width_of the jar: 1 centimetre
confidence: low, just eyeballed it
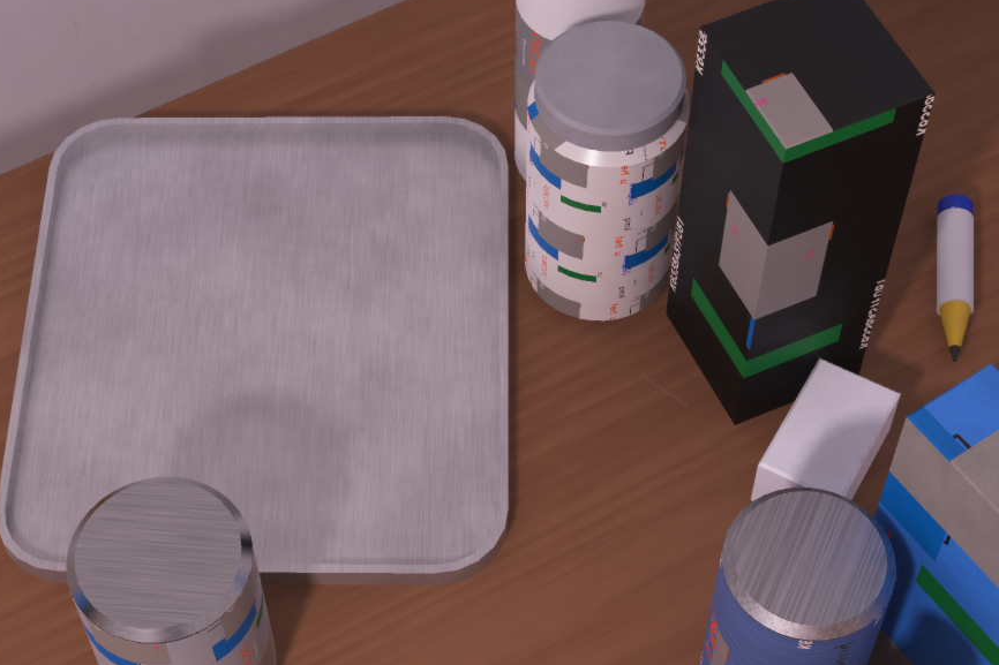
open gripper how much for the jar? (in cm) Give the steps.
Distance ≈ 90.9 cm
Edges: (527, 169), (681, 171)
Size in the image = √((681 − 527)² + (171 − 169)²) = 154 px
Focal length ≈ 2030 px
Real size = distance × size in the image ÷ focal length = 90.9 × 154 ÷ 2030 = 6.9 cm
